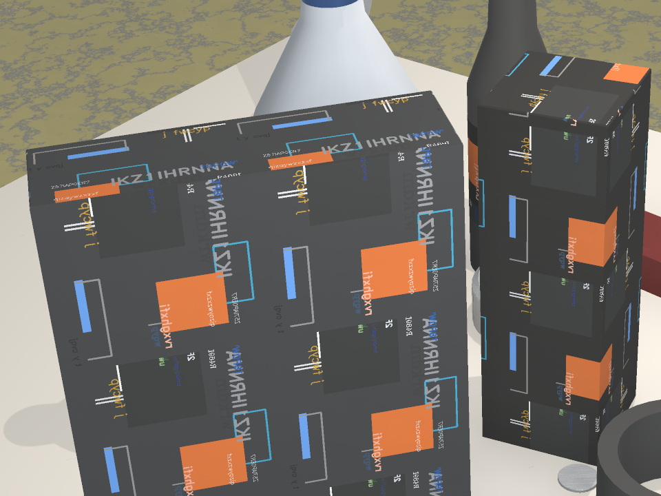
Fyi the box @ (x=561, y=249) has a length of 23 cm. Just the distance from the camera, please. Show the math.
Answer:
Physical span = 23.0 cm (your figure)
Edges: (546, 452), (565, 56)
Span in the image = √((565 − 546)² + (452 − 56)²) = 396 px
Focal length ≈ 1560 px
Distance from the camera = focal length × physical span / span in the image = 1560 × 23.0 / 396 = 90.6 cm
